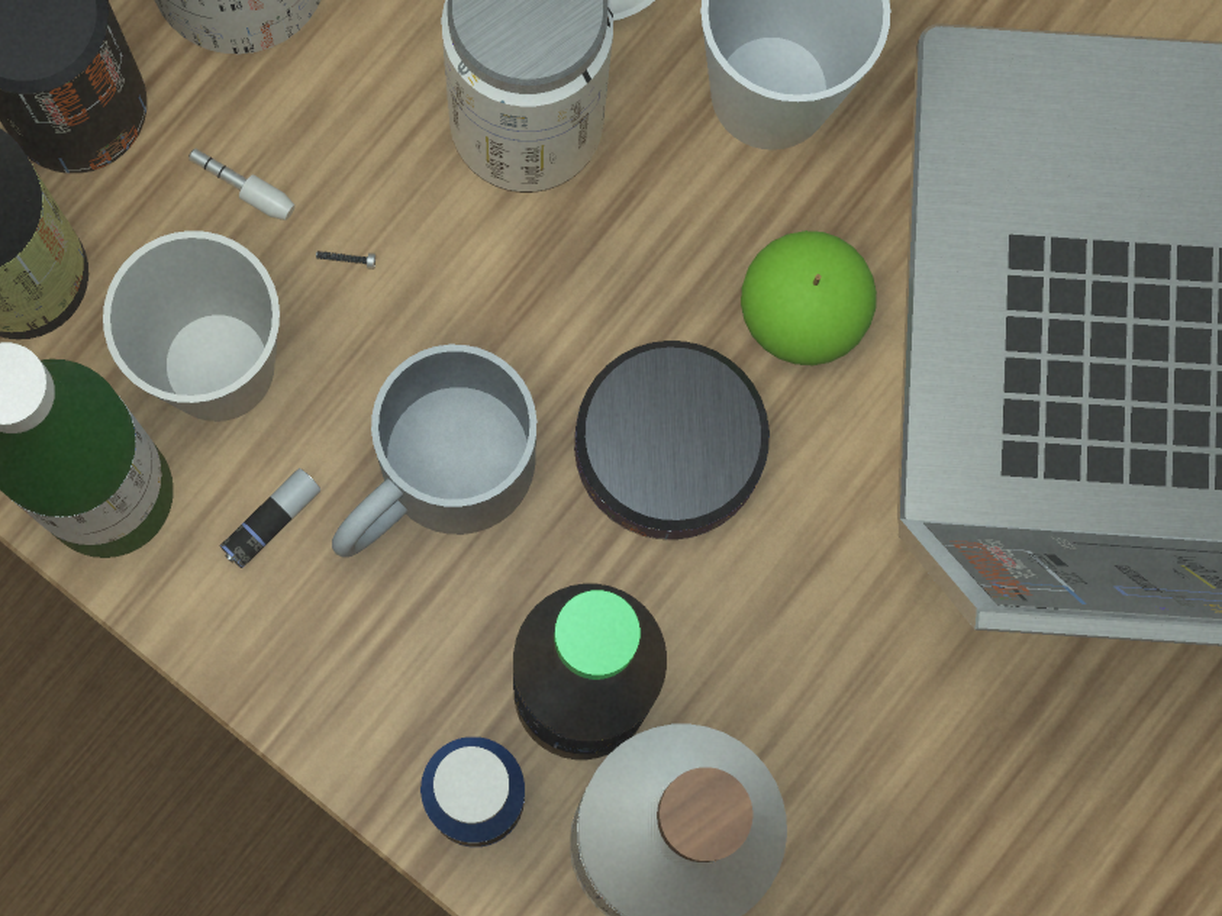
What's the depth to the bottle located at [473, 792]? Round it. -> Somewhere near 1.01 metres.
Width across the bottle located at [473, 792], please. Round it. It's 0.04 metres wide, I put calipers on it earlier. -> No need to estimate: it's 0.04 metres.
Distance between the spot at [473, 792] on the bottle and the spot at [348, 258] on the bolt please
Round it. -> It comes to 0.26 metres.
